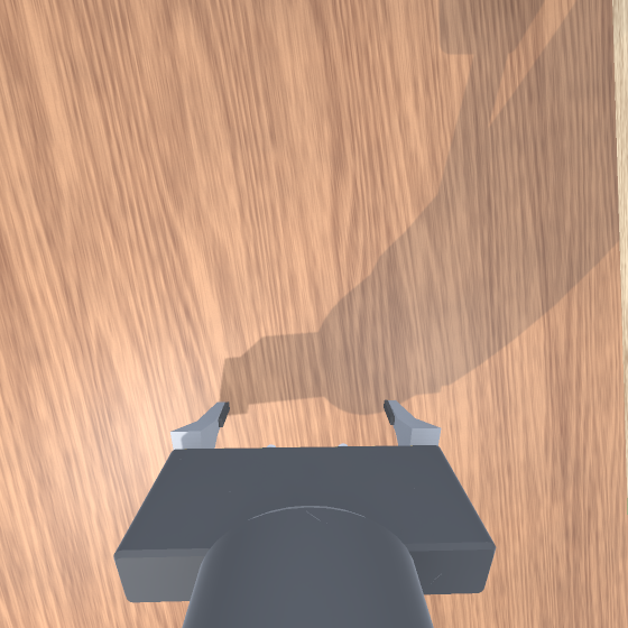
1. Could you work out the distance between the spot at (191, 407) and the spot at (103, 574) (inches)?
4.7in
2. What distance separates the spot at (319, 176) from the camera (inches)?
7.3in
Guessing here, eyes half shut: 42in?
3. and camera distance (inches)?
7.3in
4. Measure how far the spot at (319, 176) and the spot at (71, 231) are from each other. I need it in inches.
5.7in
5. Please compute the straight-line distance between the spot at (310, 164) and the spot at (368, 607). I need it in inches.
7.7in
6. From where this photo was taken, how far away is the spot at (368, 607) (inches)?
2.6in
